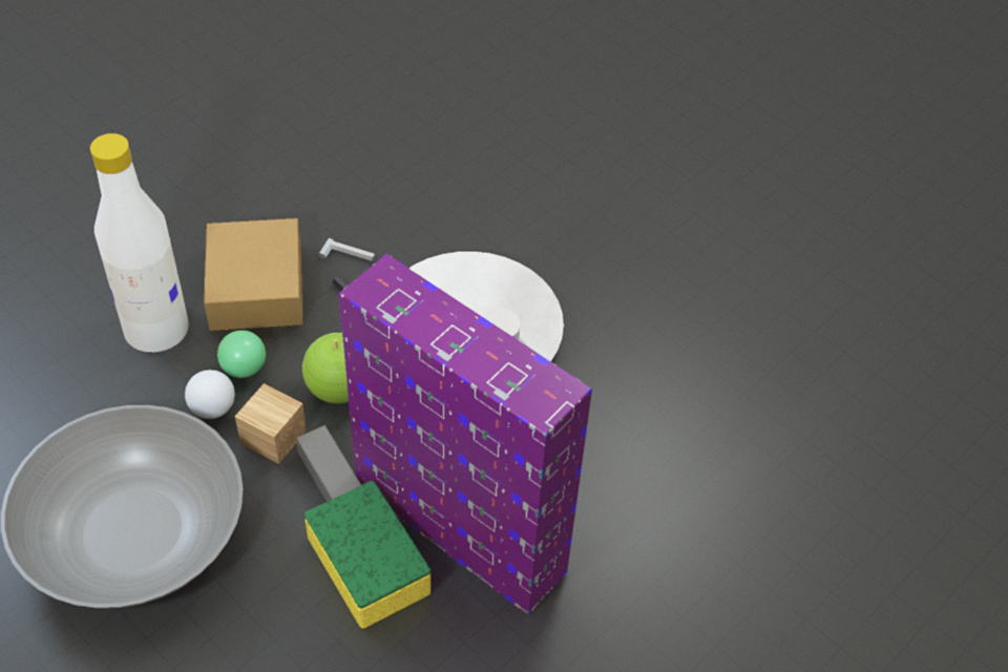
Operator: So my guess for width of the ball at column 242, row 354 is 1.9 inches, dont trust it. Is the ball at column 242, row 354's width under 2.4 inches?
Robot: yes
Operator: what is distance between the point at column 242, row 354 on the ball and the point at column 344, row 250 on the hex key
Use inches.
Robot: 7 inches
